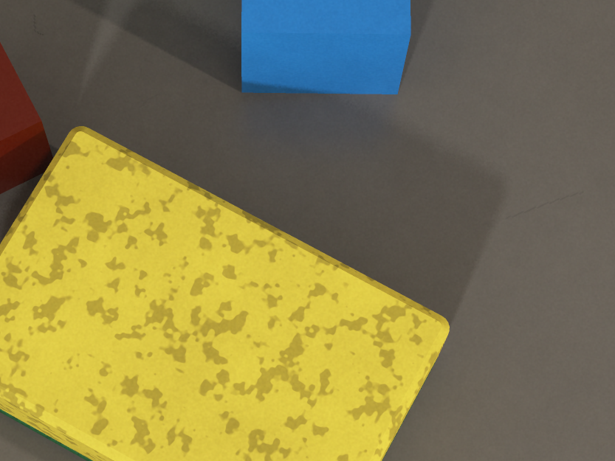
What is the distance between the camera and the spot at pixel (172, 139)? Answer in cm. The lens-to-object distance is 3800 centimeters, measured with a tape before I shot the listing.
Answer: 3800 centimeters can't be right. It looks like about 46.2 centimeters.
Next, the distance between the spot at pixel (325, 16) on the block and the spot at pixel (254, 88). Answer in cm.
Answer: 4 centimeters.
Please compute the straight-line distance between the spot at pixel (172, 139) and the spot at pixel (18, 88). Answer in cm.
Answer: 4.8 centimeters.
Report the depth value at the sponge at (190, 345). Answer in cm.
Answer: 41.4 centimeters.
